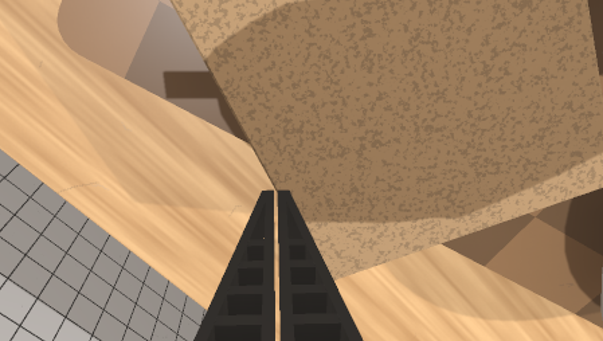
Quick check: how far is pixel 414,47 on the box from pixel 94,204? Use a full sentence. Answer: Measured in 3D, the distance from pixel 414,47 on the box to pixel 94,204 is 0.134 metres.
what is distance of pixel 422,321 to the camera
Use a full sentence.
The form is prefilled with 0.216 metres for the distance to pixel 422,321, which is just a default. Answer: The z-distance from the camera to pixel 422,321 is 0.215 metres.
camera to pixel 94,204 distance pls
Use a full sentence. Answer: Seen from the camera, pixel 94,204 lies at a depth of 0.177 metres.
